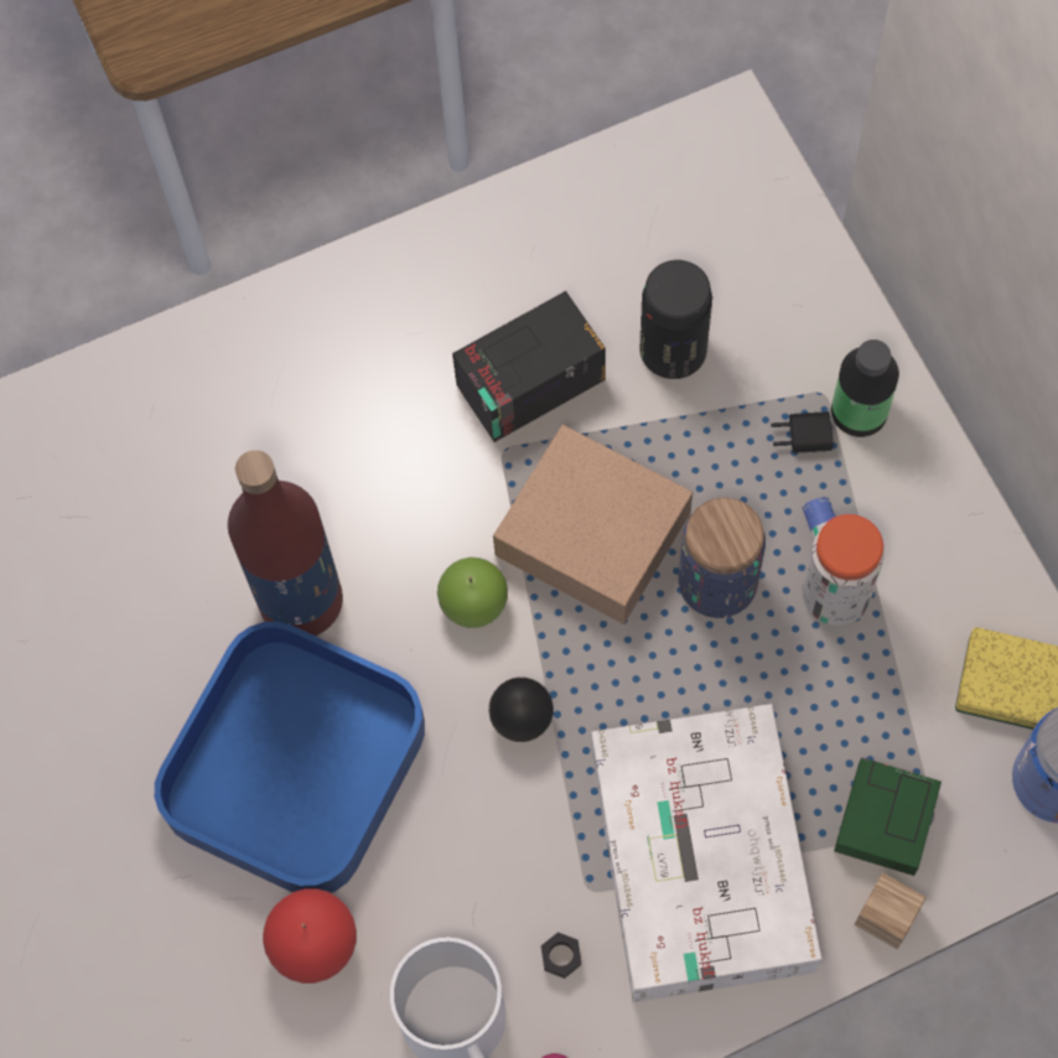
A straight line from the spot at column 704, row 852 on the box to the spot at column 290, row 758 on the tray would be 0.4 m long.
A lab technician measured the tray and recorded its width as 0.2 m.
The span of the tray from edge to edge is 0.2 m.
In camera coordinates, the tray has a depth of 2 m.
